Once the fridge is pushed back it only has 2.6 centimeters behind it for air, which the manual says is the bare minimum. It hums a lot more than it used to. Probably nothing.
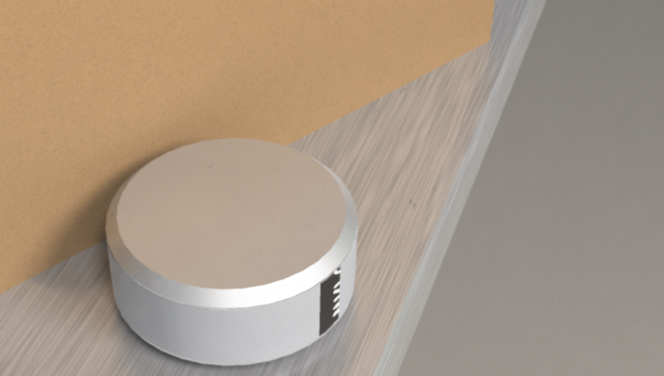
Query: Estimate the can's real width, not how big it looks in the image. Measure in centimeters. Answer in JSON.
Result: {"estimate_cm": 8.1}
